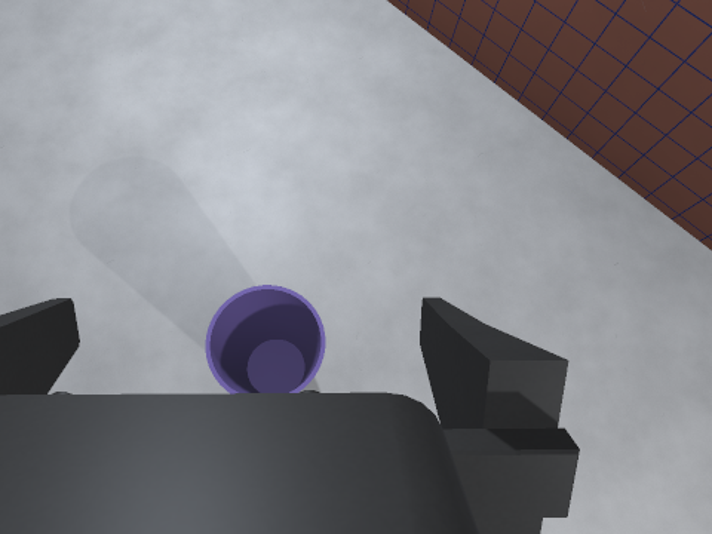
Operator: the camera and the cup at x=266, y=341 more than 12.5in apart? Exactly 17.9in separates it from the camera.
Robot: yes
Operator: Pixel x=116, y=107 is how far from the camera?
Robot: 20.7in
